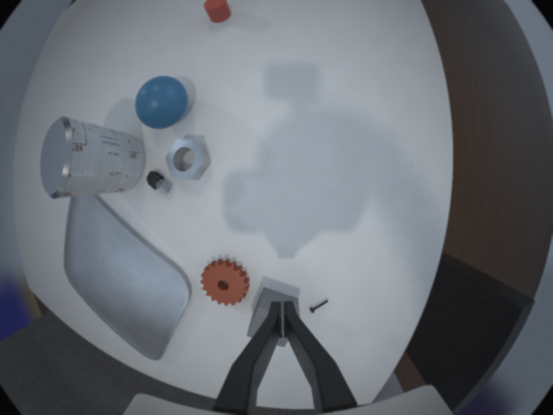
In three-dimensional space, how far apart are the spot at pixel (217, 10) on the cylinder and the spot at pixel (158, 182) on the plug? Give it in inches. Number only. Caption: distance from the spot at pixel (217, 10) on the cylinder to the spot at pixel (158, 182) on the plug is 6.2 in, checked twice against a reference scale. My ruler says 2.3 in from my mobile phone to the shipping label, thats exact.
6.2
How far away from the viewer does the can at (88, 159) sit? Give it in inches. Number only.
3.3
